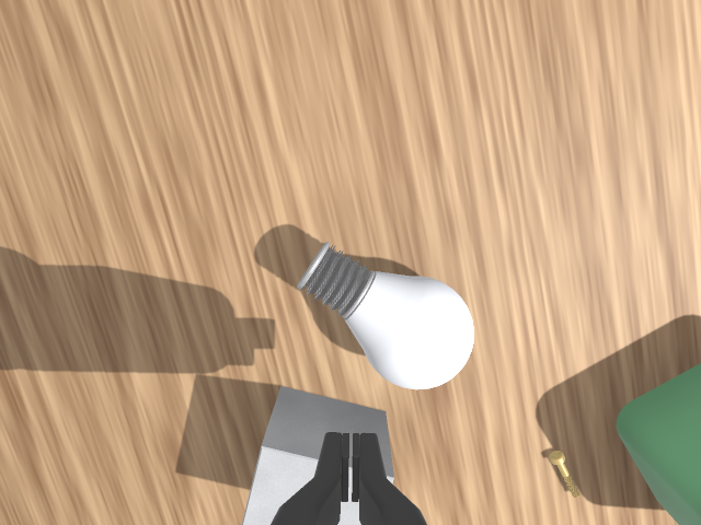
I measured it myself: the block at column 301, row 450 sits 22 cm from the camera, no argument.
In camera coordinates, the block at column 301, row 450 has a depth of 22 cm.
